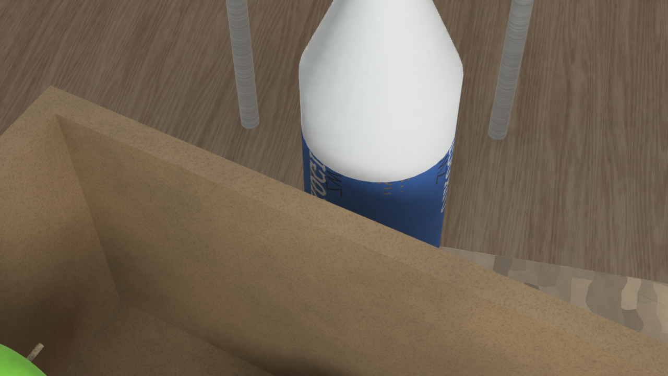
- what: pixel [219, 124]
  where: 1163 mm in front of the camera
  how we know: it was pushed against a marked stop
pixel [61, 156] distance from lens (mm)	367
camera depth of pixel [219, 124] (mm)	1163
